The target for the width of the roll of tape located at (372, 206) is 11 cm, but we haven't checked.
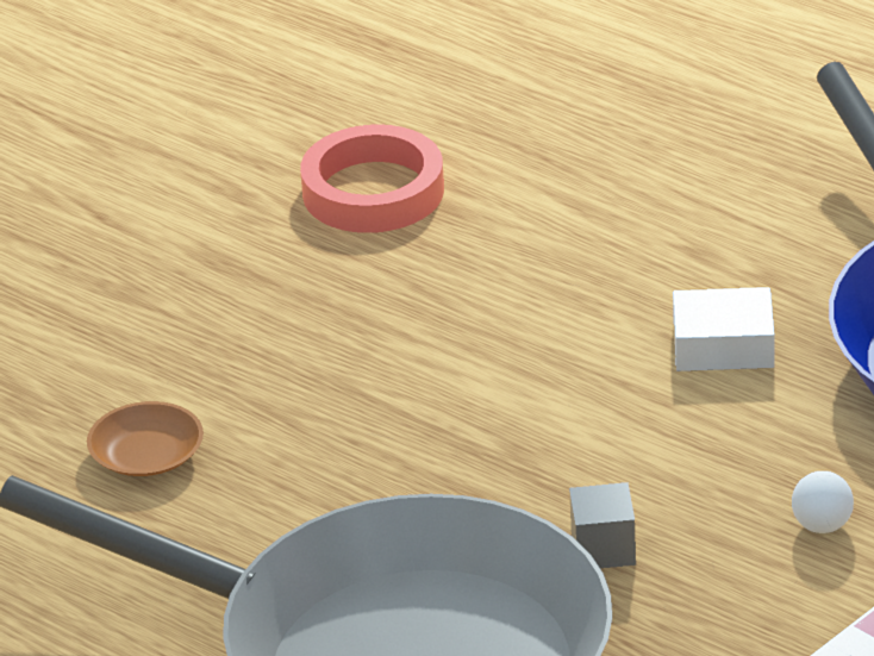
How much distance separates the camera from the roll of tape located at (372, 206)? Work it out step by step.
Real size ≈ 10.1 cm
Edges: (301, 183), (442, 173)
Size in the image = √((442 - 301)² + (183 - 173)²) = 141 px
Focal length ≈ 4160 px
Depth = focal length × real size / size in the image = 4160 × 10.1 / 141 = 298.0 cm
